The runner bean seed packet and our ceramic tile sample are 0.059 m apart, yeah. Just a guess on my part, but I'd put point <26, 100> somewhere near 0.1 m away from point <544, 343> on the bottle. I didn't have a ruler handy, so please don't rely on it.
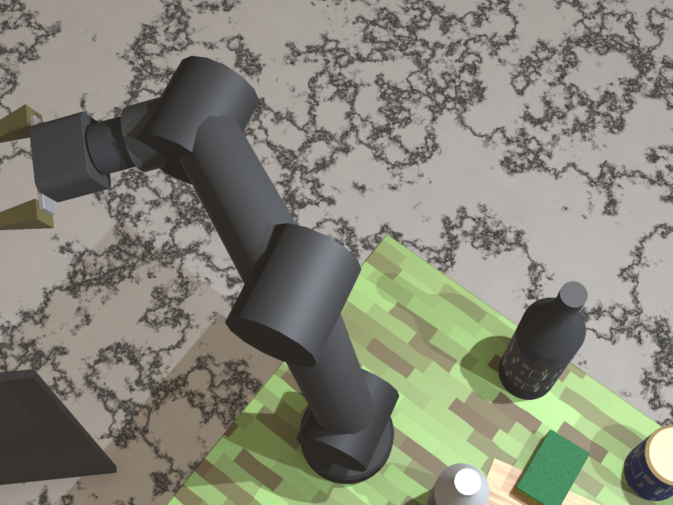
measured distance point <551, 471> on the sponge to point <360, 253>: 1.2 m.
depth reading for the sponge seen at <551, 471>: 1.4 m.
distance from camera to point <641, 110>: 2.7 m.
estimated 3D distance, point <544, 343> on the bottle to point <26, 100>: 1.8 m.
